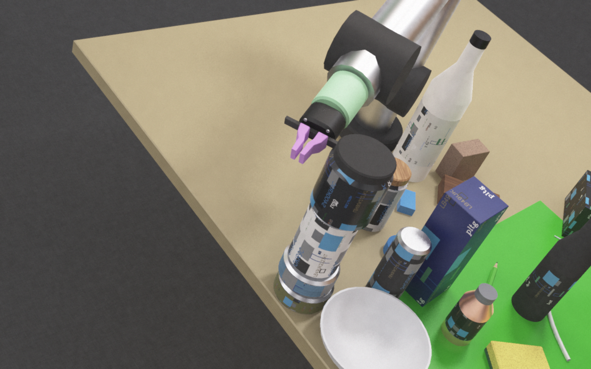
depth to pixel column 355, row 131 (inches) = 54
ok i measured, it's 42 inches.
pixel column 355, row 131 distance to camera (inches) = 42
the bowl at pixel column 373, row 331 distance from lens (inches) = 33
